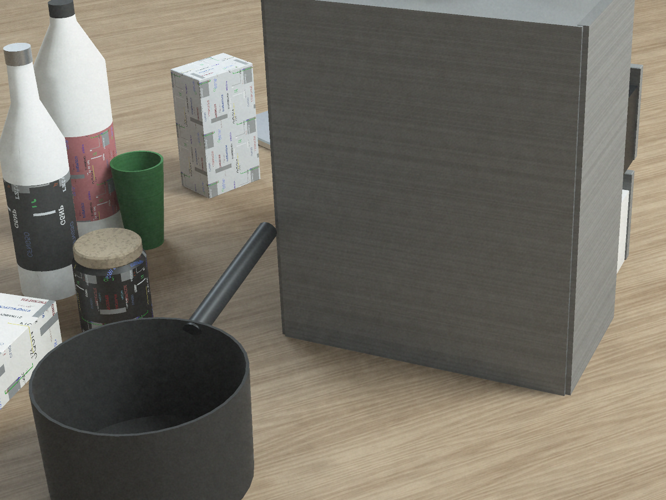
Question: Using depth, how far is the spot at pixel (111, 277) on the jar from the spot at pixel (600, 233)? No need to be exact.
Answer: 0.5 m

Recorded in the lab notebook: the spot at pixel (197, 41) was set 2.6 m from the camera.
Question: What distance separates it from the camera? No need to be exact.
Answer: 2.6 m

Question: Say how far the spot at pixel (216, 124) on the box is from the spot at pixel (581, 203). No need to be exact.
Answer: 0.7 m

